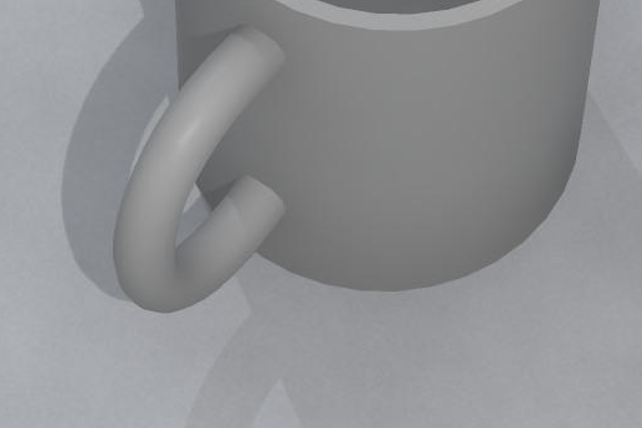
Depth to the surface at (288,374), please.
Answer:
25.5 in.
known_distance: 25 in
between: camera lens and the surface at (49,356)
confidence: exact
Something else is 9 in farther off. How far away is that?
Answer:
That would be 34 in.
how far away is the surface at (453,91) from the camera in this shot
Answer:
Depth: 23.1 in.
